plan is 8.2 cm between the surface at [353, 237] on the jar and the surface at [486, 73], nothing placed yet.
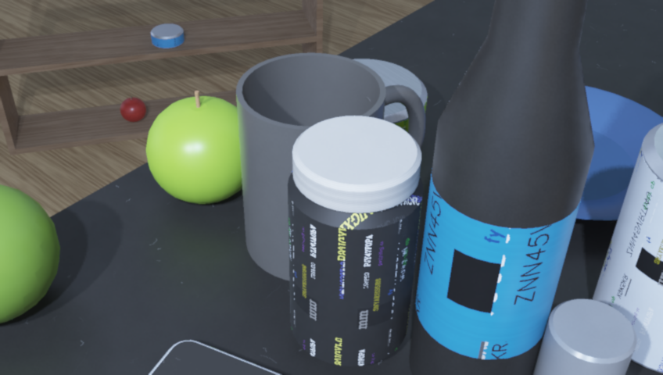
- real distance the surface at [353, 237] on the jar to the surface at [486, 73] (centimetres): 9.2
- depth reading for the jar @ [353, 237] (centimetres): 32.4
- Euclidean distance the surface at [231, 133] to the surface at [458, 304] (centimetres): 18.6
